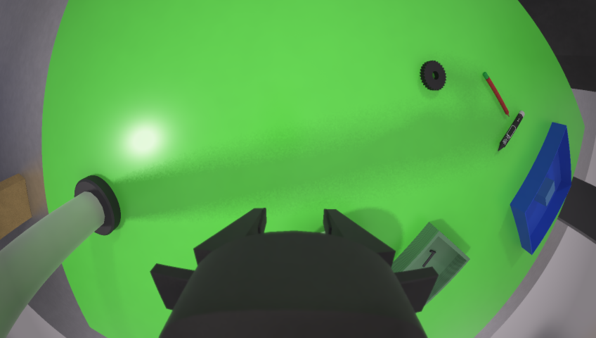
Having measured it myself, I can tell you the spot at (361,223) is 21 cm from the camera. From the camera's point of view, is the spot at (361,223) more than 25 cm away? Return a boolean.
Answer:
false
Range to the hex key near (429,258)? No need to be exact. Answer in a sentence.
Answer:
The camera sees the hex key near (429,258) at a depth of 23 cm.
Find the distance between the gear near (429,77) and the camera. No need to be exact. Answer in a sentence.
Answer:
Measured from the camera, the gear near (429,77) is 17 cm away.
